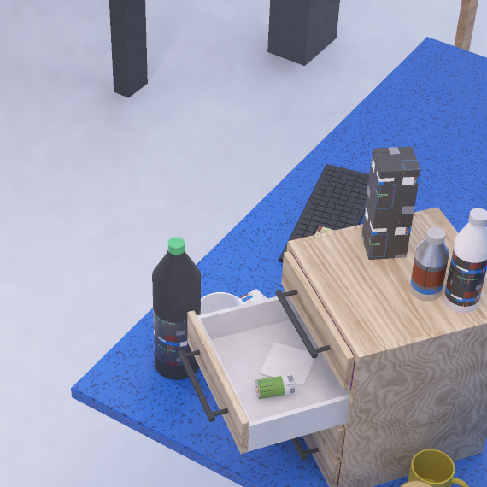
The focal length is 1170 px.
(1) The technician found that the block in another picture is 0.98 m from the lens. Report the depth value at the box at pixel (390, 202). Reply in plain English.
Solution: I'd estimate 1.92 m.
